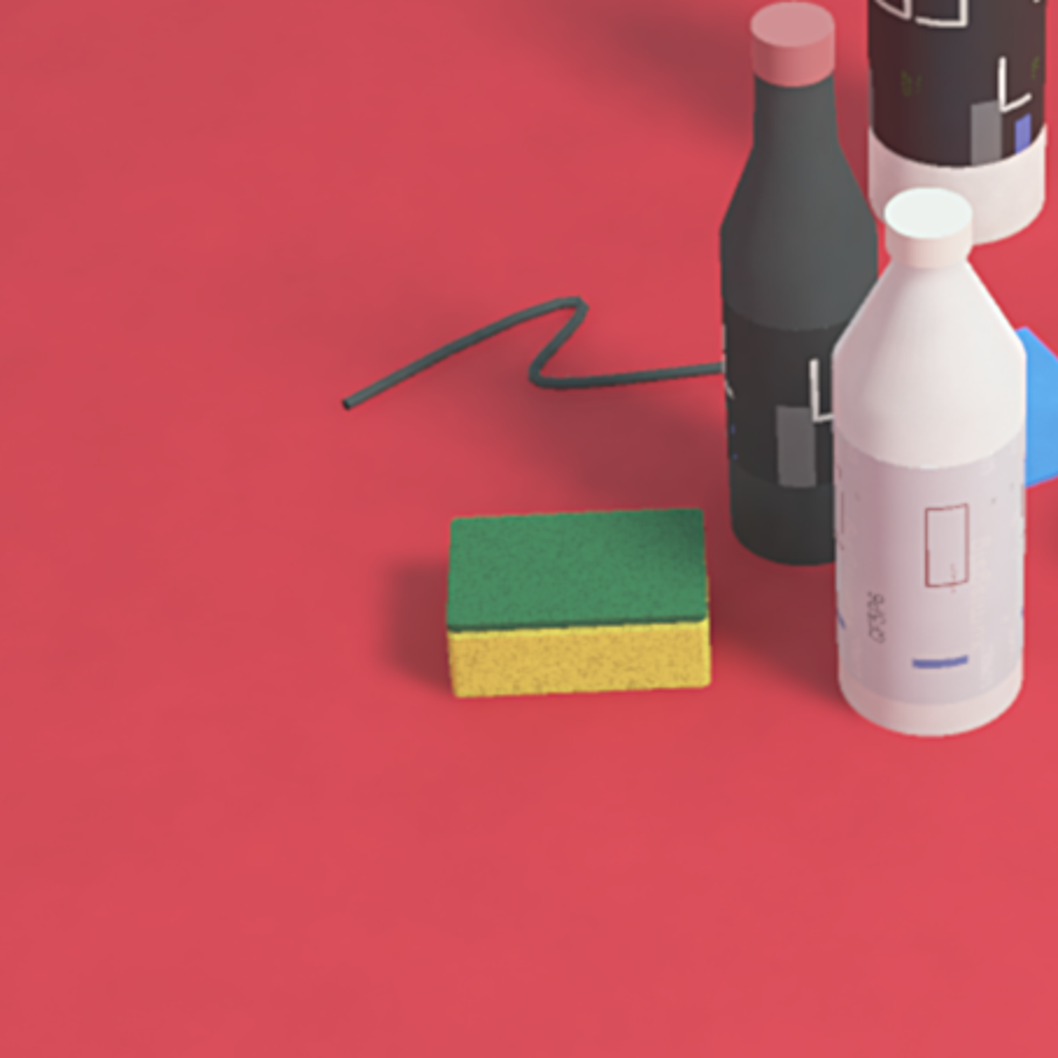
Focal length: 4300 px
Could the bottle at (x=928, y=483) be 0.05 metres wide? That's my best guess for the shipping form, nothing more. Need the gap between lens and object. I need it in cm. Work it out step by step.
Real size: about 6.8 cm
Opposite edges: (835, 462), (1024, 462)
Size in pixels = 1024 - 835 = 189 px
Distance from the camera = focal length * real size / size in pixels = 4300 * 6.8 / 189 = 154.7 cm
